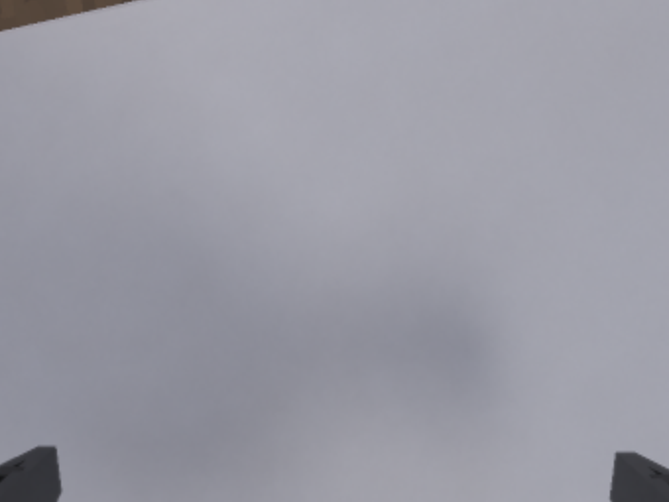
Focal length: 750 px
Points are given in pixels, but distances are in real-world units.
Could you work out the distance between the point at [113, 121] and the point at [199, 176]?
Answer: 25 mm.
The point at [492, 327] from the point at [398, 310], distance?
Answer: 23 mm.
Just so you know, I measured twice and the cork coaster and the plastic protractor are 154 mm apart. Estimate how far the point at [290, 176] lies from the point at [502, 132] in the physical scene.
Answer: 54 mm.
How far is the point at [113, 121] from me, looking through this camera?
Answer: 182 mm.
